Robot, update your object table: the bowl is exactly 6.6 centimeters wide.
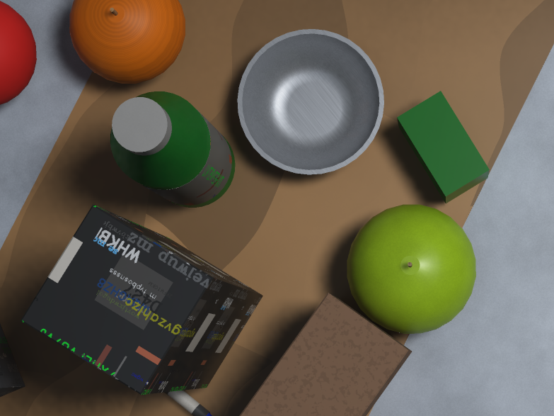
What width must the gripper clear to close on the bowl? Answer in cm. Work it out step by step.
Real size ≈ 6.6 cm (as stated)
So the width is 6.6 cm.
